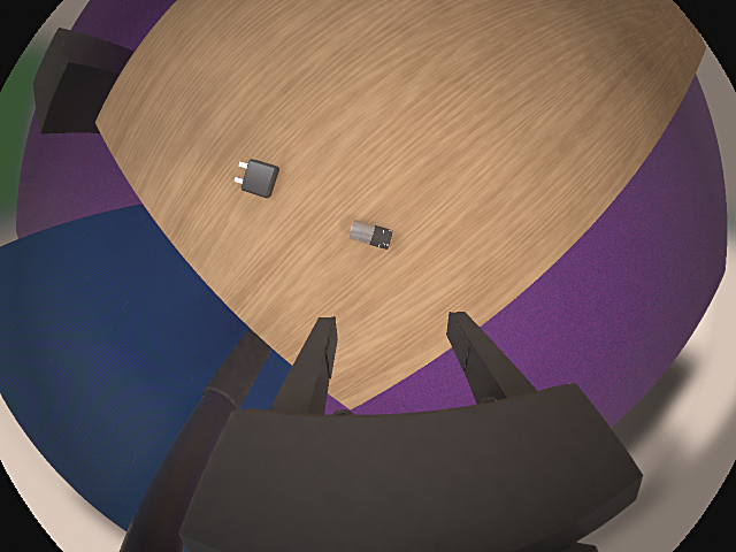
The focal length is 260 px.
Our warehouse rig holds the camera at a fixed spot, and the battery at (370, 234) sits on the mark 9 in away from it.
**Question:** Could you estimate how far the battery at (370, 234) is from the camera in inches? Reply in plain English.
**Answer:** The battery at (370, 234) has a depth from the camera of 9 in.

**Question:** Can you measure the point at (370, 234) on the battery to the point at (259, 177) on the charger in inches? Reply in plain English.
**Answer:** The vector from the point at (370, 234) on the battery to the point at (259, 177) on the charger has a length of 4.8 in.

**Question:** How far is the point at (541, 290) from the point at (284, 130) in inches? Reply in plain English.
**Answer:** The 3D distance between the point at (541, 290) and the point at (284, 130) comes to 46.6 in.

